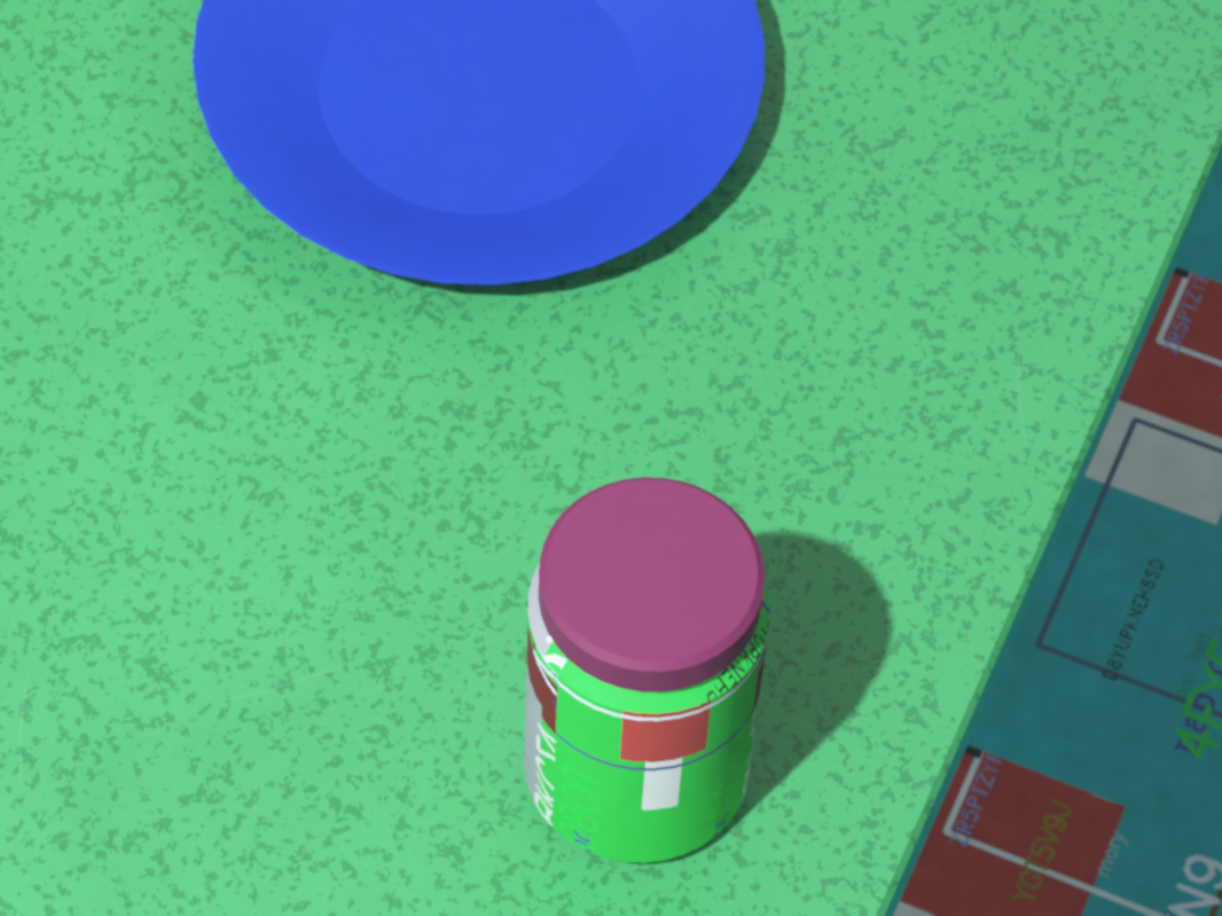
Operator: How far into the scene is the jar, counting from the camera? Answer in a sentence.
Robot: It's 1000 mm away.
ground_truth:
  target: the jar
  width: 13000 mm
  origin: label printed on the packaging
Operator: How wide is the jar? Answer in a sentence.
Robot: That 13000 mm doesn't fit this picture. I'd estimate 63 mm.
